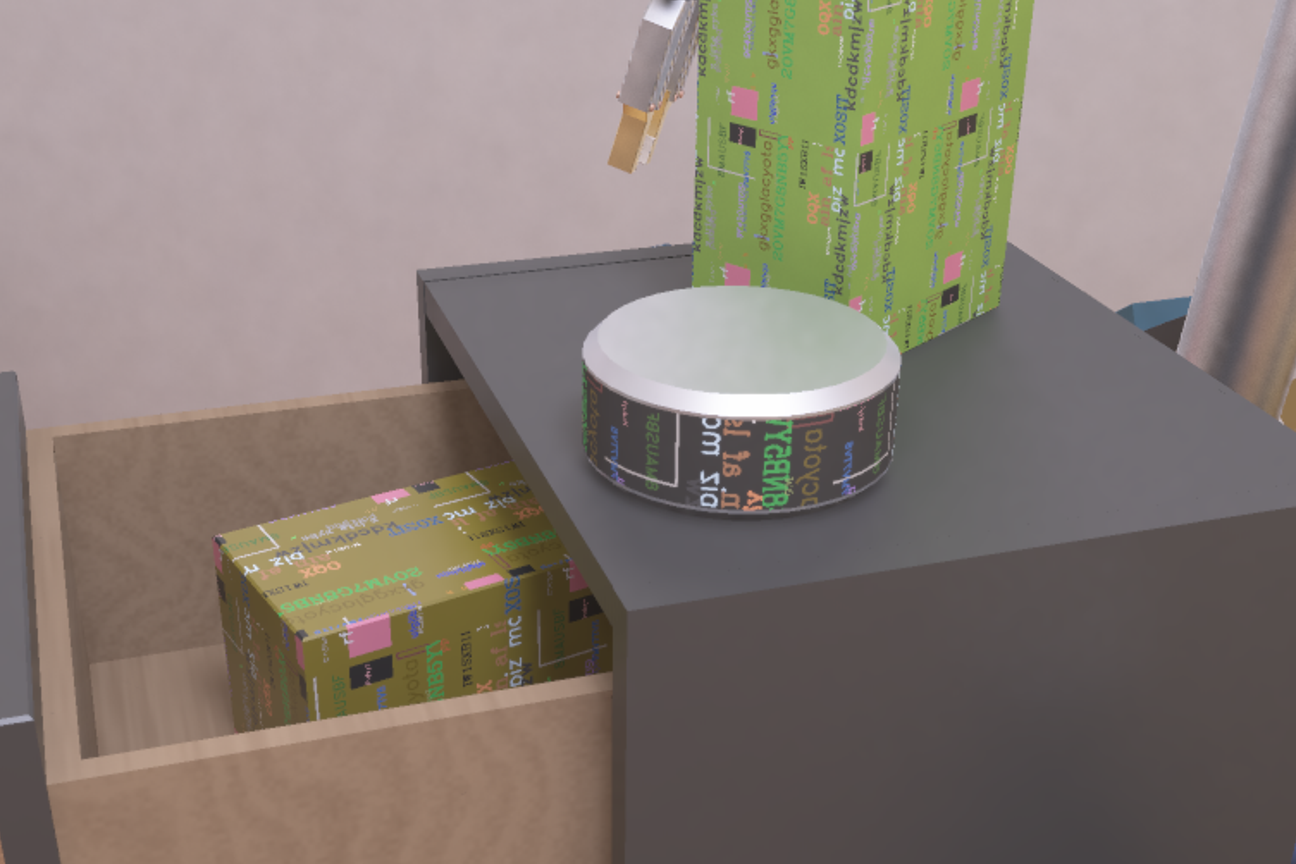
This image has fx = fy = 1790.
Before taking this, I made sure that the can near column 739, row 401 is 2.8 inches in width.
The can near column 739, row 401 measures 2.8 inches across.
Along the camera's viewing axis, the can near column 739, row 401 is 15.2 inches out.
